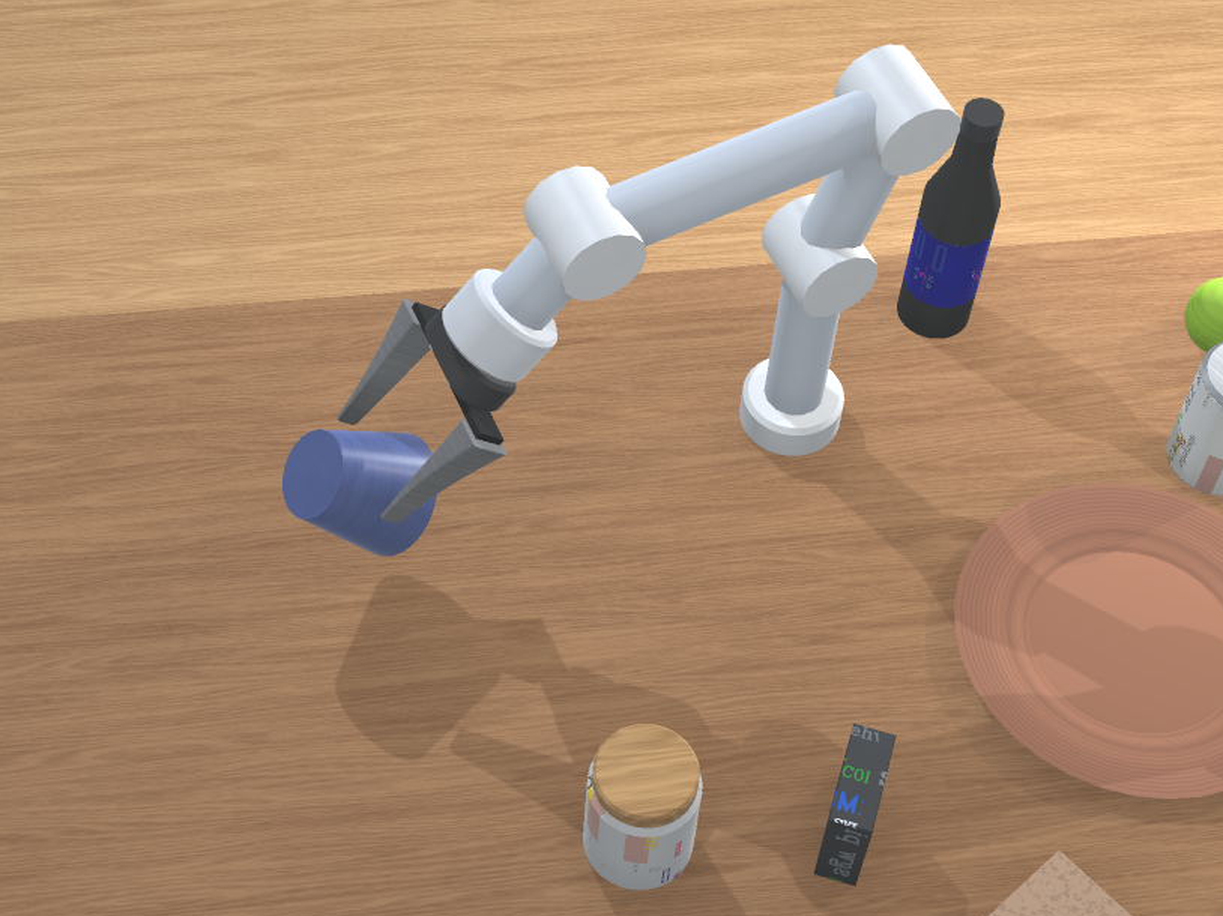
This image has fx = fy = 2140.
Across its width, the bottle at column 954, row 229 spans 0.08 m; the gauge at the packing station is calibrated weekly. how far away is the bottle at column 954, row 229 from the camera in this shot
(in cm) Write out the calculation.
Real size ≈ 8.0 cm (your figure)
Edge pixels: (920, 208), (993, 227)
Size in the image = sqrt((993 - 920)^2 + (227 - 208)^2) = 75 px
Depth = focal length * real size / size in the image = 2140 * 8.0 / 75 = 228.3 cm
